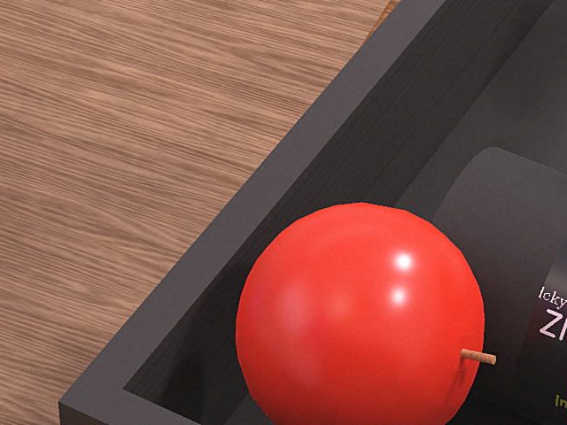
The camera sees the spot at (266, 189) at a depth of 0.705 m.
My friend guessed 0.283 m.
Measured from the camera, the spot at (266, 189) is 0.705 m away.
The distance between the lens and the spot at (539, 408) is 0.699 m.
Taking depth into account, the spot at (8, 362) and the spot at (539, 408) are 1.053 m apart.
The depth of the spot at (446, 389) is 0.647 m.
